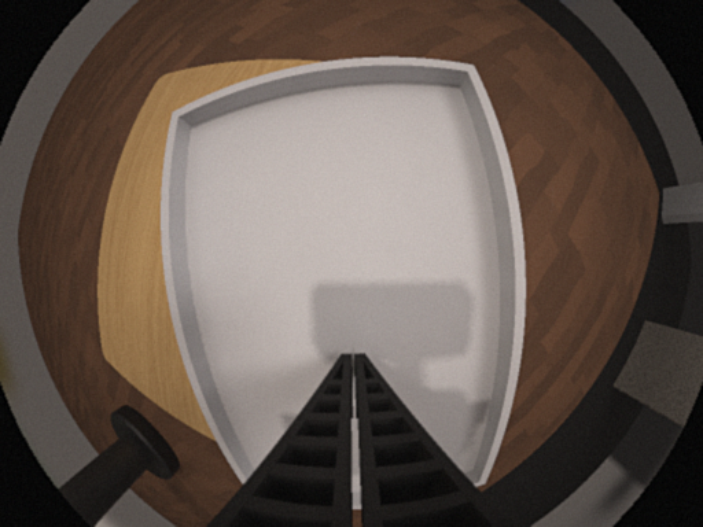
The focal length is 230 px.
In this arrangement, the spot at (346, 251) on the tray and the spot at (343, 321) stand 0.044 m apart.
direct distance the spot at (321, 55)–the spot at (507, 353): 0.275 m
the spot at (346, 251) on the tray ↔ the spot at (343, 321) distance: 0.044 m
